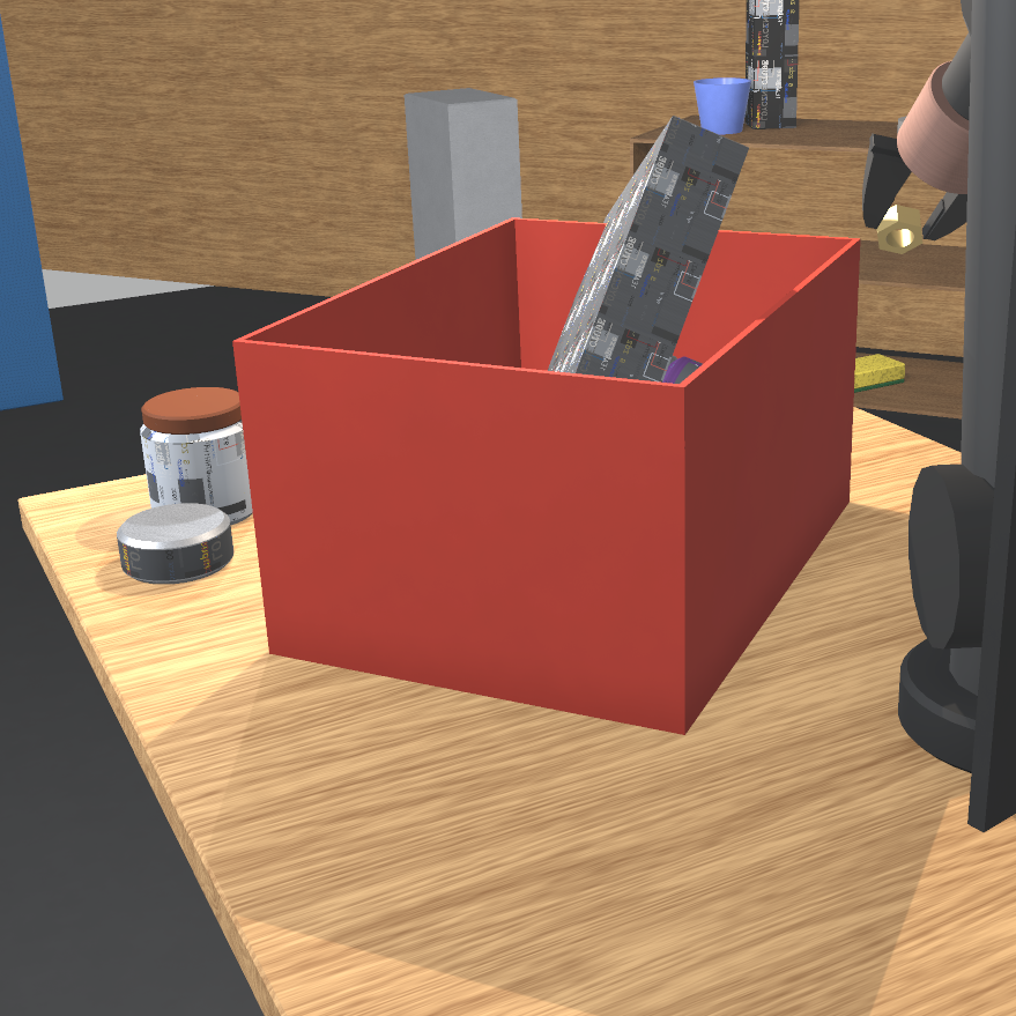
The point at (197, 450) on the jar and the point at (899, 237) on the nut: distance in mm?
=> Around 572 mm.
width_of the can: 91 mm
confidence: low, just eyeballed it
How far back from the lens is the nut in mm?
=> Around 1138 mm.
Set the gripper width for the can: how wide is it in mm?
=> Around 84 mm.
